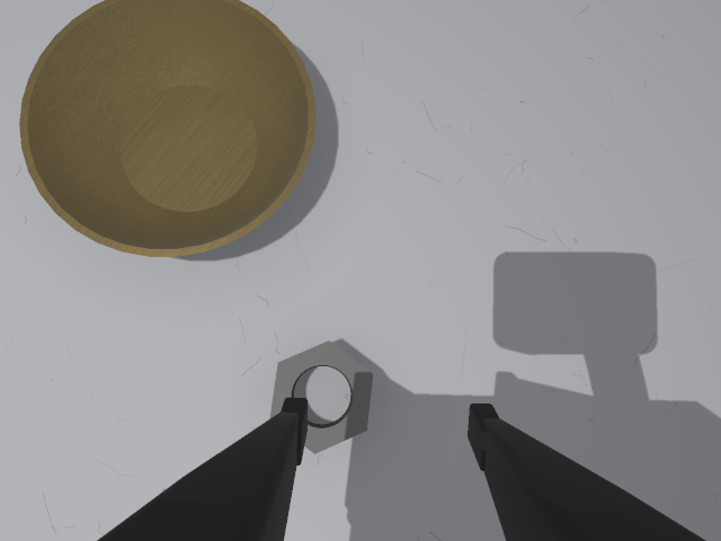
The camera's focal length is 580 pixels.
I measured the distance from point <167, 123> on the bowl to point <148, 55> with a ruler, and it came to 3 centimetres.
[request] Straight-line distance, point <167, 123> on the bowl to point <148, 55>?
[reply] 3 centimetres
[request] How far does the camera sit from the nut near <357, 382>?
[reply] 23 centimetres
